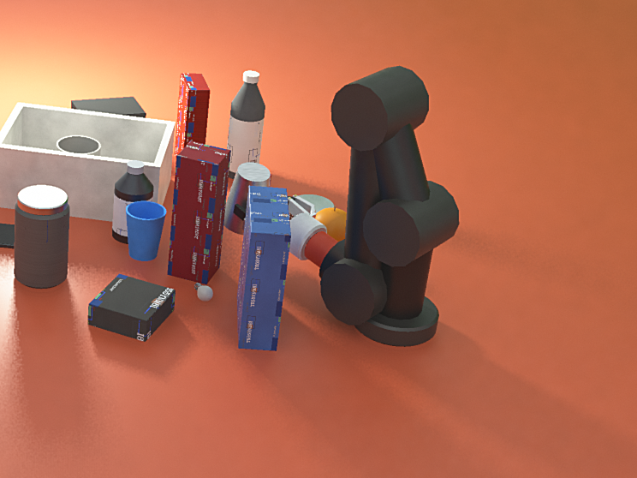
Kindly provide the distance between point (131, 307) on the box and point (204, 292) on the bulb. They're about 0.15 m apart.
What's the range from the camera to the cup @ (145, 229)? It's roughly 2.41 m from the lens.
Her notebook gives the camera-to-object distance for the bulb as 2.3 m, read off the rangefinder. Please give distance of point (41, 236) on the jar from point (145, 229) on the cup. I get 0.2 m.
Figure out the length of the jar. It's 0.16 m long.
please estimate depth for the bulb No need to estimate: it's 2.3 m.
